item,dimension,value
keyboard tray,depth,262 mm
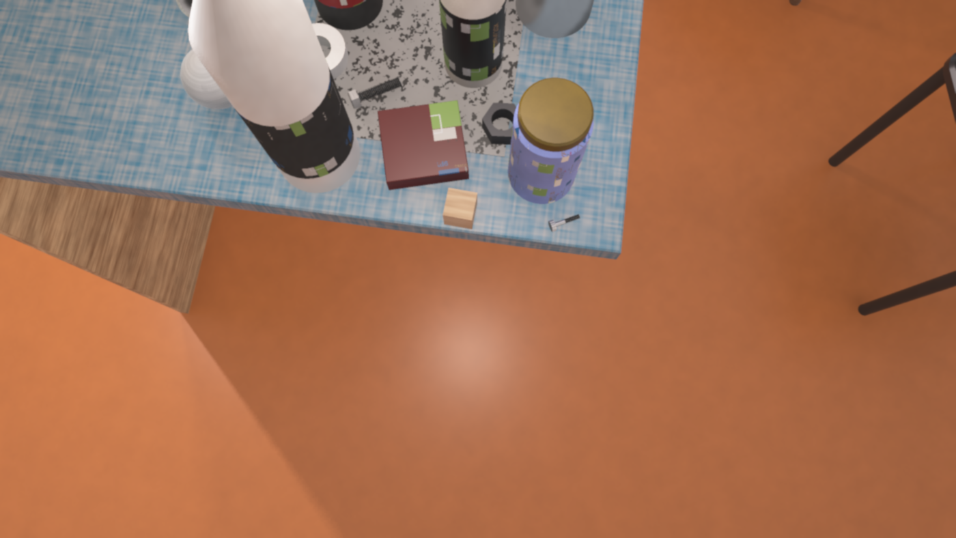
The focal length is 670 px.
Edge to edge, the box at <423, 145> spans 84 mm.
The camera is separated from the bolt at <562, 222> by 697 mm.
